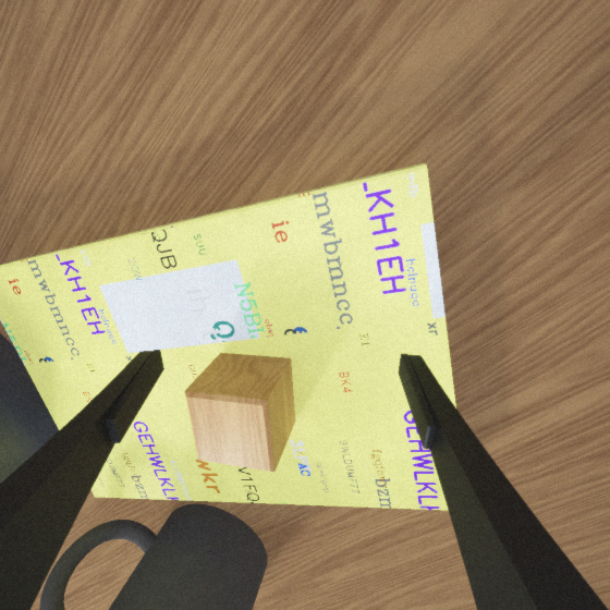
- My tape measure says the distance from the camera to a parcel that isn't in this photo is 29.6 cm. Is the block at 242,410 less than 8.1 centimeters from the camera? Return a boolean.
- False
